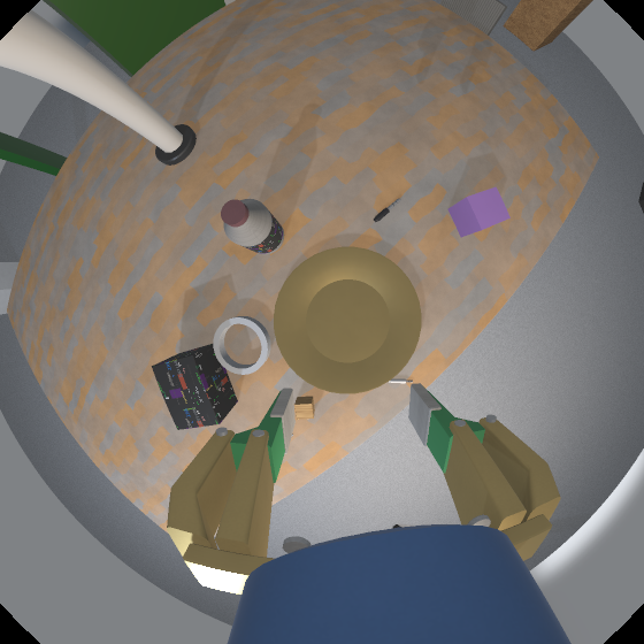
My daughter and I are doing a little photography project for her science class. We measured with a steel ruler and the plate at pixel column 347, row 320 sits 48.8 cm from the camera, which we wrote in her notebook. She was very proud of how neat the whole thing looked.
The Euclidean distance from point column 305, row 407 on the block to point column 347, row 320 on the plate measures 18.2 cm.
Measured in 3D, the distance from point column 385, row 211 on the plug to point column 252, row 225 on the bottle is 25.3 cm.
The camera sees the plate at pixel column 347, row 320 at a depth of 48.8 cm.
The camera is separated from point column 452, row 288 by 47.7 cm.
